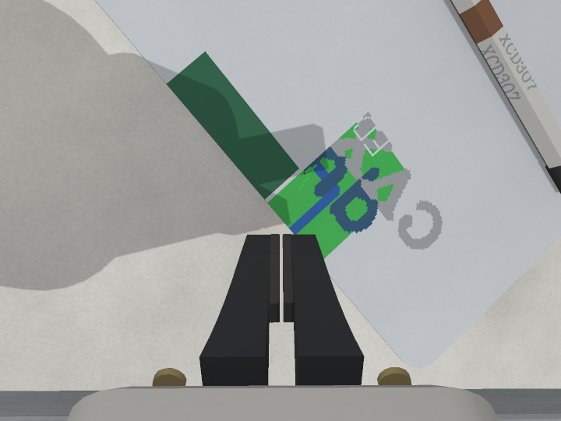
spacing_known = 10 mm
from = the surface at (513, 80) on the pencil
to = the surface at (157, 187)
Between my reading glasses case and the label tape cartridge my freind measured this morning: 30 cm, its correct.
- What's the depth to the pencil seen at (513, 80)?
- 14.5 cm
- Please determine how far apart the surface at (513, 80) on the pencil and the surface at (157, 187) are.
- About 10.5 cm, going by the photo. Is 10 mm a typo?
